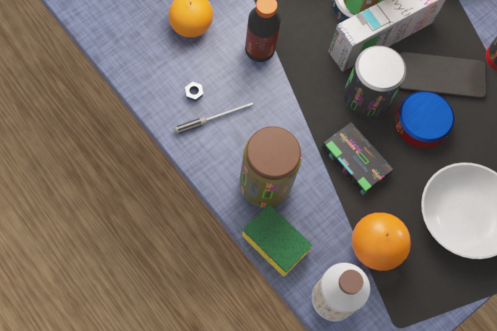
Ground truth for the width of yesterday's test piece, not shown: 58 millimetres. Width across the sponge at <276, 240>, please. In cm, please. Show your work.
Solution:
Distance from the camera: about 110.8 cm
Edge pixels: (254, 218), (298, 261)
Apparent size = sqrt((298 - 254)^2 + (261 - 218)^2) = 62 px
Focal length: about 770 px
Actual size = distance from the camera * apparent size / focal length = 110.8 * 62 / 770 = 8.9 cm
